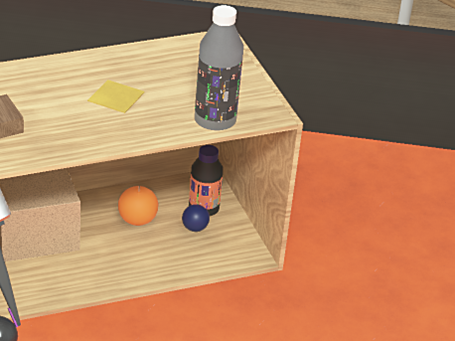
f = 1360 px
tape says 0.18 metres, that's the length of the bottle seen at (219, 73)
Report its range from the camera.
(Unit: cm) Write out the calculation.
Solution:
True size = 18.0 cm (as stated)
Opposite edges: (213, 130), (225, 6)
Apparent size = √((225 − 213)² + (130 − 6)²) = 125 px
Depth = focal length × true size / apparent size = 1360 × 18.0 / 125 = 195.8 cm
